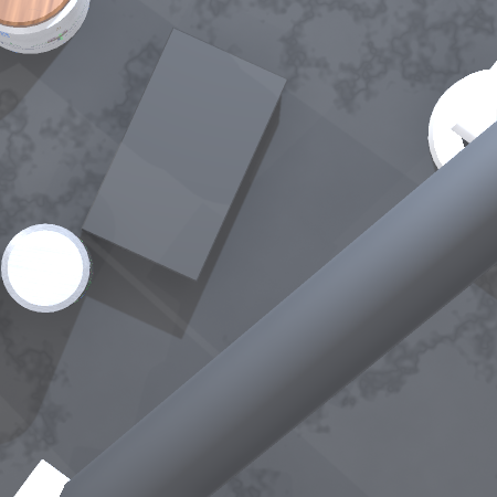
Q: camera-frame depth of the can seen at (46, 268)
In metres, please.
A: 1.43 m.
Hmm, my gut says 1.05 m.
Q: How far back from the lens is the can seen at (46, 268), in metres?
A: 1.43 m.
